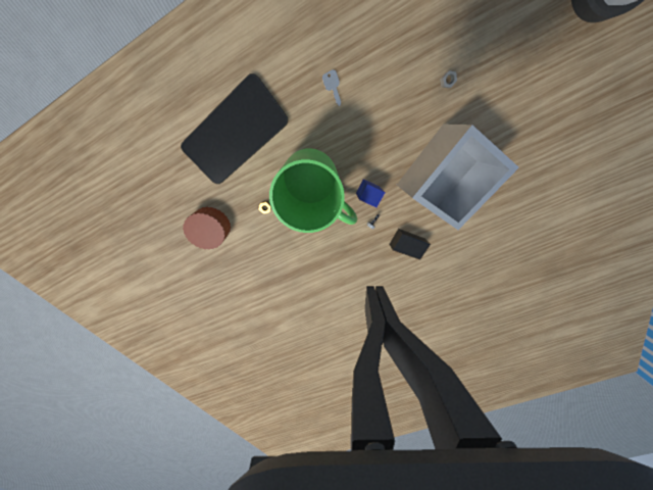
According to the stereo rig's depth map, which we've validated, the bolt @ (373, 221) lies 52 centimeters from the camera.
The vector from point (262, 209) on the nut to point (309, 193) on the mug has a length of 11 centimeters.
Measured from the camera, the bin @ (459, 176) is 49 centimeters away.
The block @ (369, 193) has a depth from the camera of 45 centimeters.
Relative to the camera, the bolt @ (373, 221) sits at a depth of 52 centimeters.
